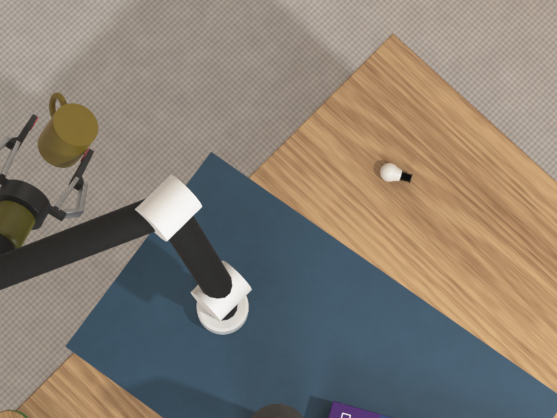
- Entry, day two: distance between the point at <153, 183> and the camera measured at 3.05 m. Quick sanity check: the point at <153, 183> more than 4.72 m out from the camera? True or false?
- false
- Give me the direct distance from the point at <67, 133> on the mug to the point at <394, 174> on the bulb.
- 0.47 m
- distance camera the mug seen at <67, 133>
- 2.28 m
